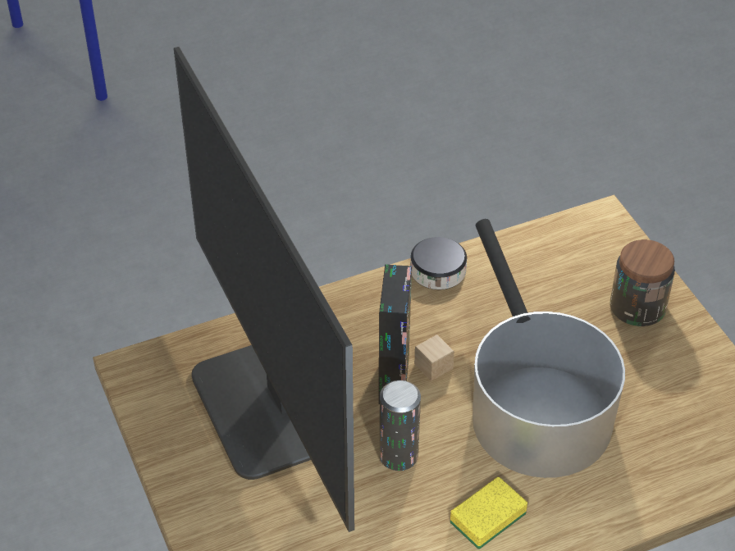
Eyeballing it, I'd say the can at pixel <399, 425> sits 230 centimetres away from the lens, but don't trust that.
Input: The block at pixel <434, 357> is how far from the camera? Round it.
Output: 205 centimetres.
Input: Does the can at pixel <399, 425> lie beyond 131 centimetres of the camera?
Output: Yep.
